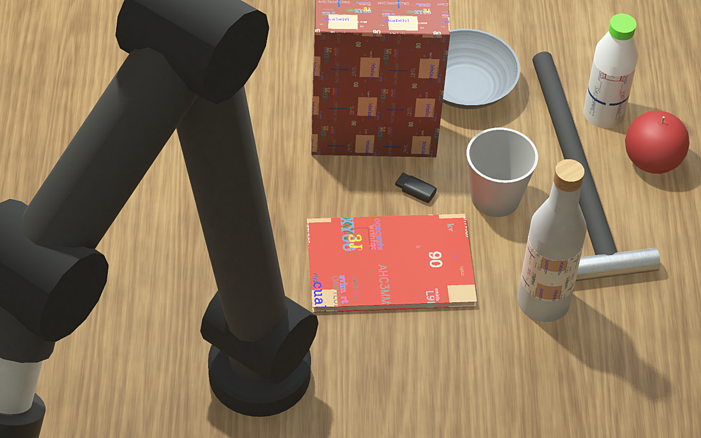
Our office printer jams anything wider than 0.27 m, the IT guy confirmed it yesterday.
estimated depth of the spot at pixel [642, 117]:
2.2 m.
